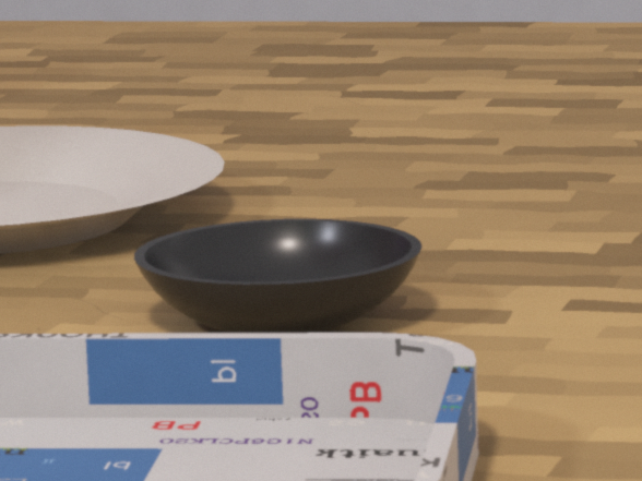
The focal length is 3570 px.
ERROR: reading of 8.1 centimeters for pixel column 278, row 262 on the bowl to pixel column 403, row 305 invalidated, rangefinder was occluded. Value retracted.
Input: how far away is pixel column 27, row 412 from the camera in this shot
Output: 91.9 centimeters
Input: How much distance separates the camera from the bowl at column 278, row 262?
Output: 105 centimeters
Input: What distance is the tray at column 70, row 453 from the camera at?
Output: 88.5 centimeters
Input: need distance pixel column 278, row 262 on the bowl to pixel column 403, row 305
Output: 4.1 centimeters
